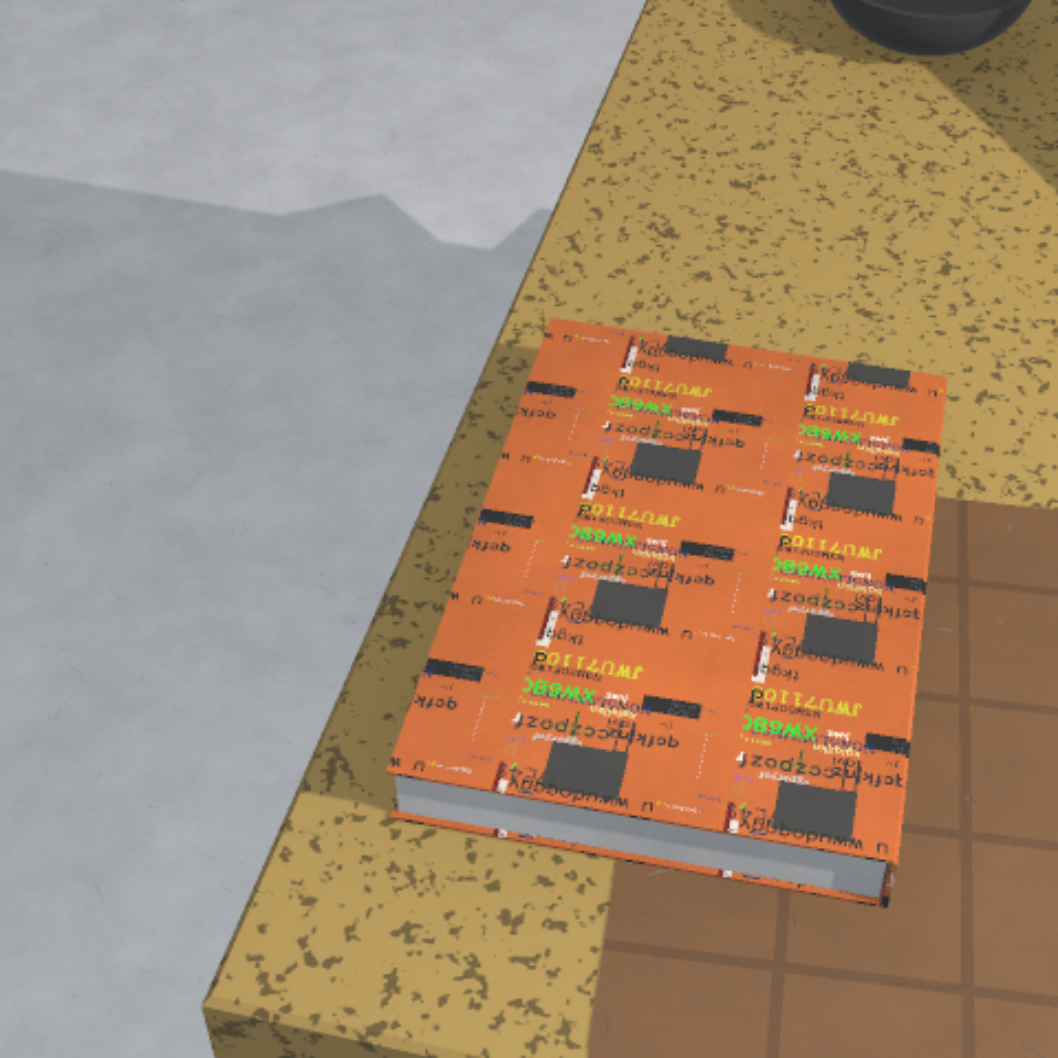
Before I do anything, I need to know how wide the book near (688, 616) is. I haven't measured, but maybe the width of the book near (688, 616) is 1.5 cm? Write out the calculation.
Distance from the camera ≈ 49.0 cm
Endpoints: (463, 562), (919, 642)
Apparent size = √((919 - 463)² + (642 - 562)²) = 463 px
Focal length ≈ 1790 px
Real size = distance from the camera × apparent size / focal length = 49.0 × 463 / 1790 = 12.7 cm
